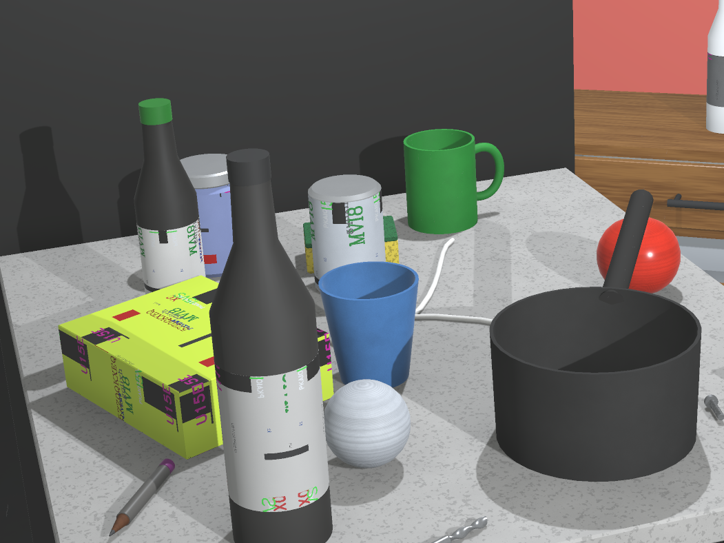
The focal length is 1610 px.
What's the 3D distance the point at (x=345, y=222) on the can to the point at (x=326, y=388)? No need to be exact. It comes to 23 centimeters.
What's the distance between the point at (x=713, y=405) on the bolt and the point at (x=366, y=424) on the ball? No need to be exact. Estimated: 30 centimeters.
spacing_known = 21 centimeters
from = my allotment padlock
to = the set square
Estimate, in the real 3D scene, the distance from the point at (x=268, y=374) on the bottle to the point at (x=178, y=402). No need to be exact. My estimate is 21 centimeters.
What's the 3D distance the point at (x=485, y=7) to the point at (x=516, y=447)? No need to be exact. 72 centimeters or so.
